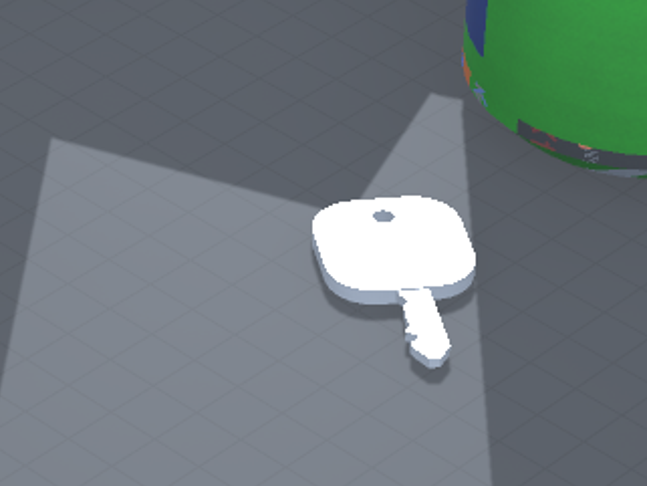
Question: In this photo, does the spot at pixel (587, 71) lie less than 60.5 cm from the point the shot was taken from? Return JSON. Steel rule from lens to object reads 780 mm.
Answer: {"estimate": false}

